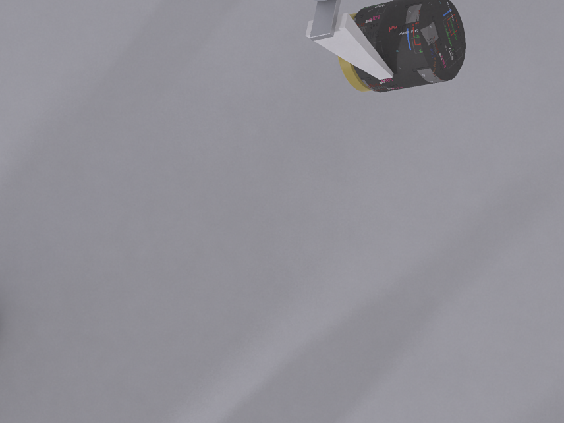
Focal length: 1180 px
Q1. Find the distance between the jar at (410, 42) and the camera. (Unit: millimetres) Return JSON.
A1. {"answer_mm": 1103}

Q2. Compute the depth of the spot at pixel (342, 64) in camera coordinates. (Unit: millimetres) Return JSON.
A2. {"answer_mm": 1156}

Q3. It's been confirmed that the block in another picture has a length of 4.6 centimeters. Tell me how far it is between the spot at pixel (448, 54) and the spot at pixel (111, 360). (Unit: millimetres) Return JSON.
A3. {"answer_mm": 499}

